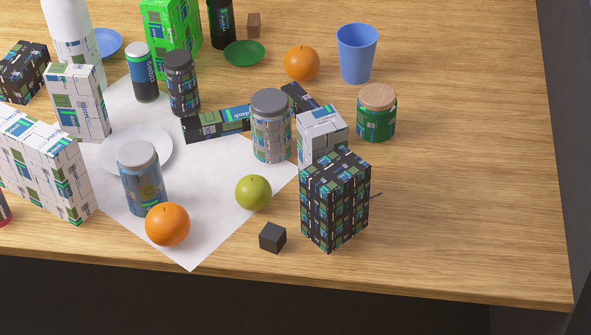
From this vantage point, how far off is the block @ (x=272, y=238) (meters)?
1.36 meters
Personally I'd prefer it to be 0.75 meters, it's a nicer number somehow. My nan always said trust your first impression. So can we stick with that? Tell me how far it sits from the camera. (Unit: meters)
1.36 meters
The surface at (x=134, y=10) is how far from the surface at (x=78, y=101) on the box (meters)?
0.5 meters
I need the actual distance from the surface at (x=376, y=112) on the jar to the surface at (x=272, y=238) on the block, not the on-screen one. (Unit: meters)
0.34 meters
